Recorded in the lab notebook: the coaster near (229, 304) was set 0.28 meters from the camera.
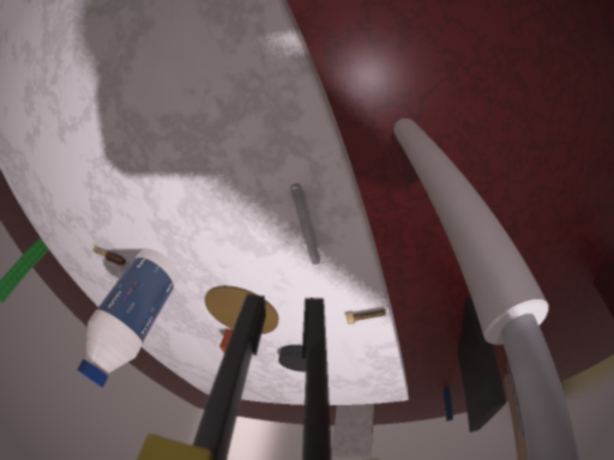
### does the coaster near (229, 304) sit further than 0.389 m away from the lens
Nope.

